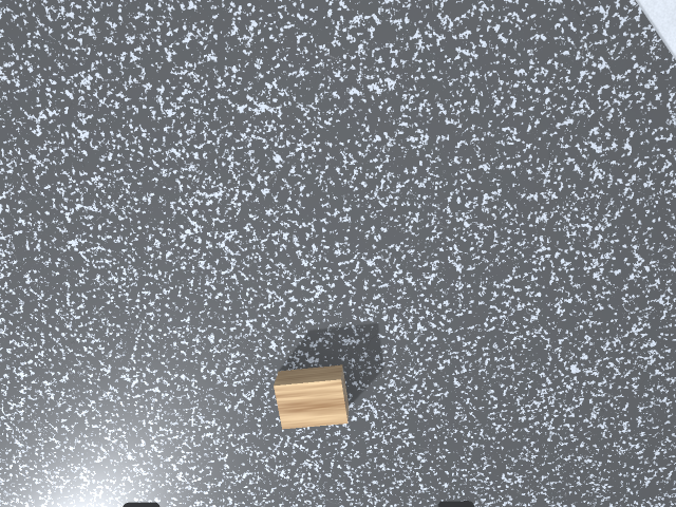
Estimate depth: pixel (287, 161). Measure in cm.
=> 21.1
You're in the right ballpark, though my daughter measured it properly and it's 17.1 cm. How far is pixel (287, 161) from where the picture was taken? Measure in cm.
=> 17.1
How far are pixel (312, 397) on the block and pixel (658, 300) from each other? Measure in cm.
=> 12.7
